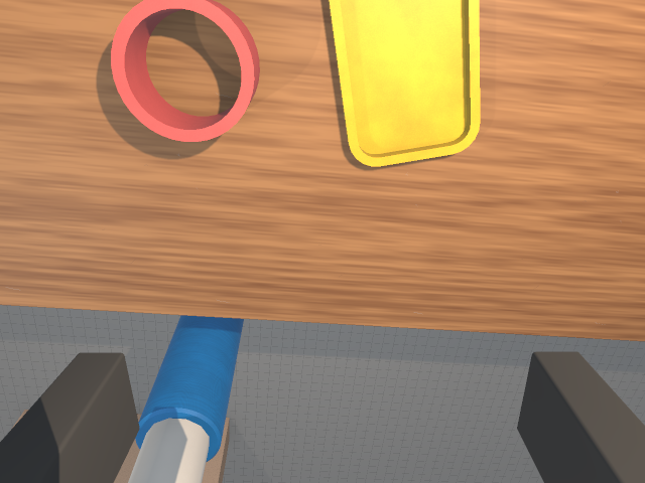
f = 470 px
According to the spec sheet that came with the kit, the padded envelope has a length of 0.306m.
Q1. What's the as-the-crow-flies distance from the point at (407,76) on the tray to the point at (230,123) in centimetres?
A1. approx. 14.1 cm

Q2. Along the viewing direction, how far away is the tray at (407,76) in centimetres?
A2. approx. 35.9 cm

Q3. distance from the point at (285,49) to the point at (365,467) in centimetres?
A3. approx. 166.8 cm

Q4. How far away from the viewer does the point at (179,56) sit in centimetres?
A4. approx. 34.9 cm

